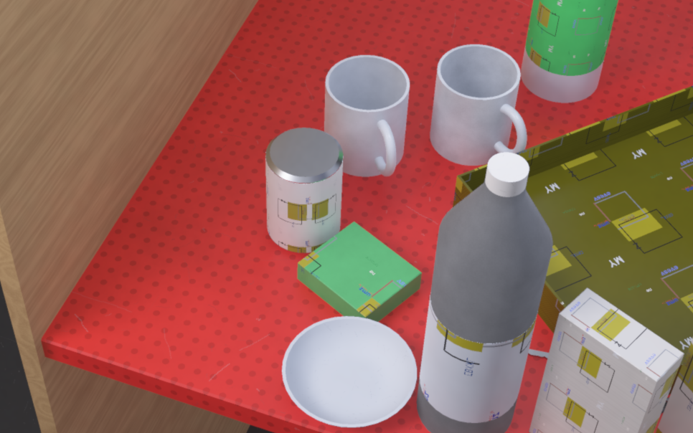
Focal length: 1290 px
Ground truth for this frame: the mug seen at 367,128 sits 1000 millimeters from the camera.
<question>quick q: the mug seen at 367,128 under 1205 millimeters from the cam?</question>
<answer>yes</answer>
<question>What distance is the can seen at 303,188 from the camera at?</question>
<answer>about 926 millimeters</answer>
